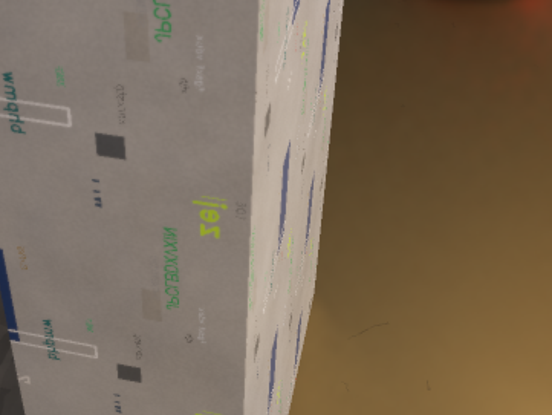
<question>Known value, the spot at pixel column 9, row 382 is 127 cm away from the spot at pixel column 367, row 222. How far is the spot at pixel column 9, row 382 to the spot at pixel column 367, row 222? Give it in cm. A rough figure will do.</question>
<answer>127 cm.</answer>
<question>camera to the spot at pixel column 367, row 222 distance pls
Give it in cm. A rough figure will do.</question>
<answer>Approx. 57 cm.</answer>
